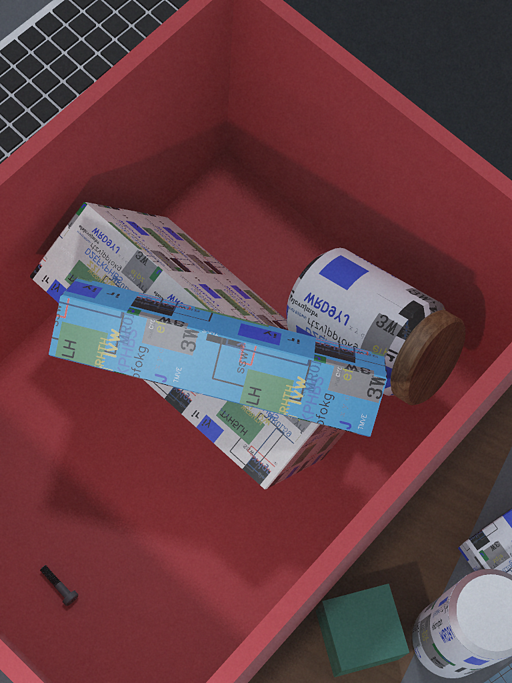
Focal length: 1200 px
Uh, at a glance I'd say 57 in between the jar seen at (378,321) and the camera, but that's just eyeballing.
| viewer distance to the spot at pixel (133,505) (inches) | 33.7 |
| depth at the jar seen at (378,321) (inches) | 30.7 |
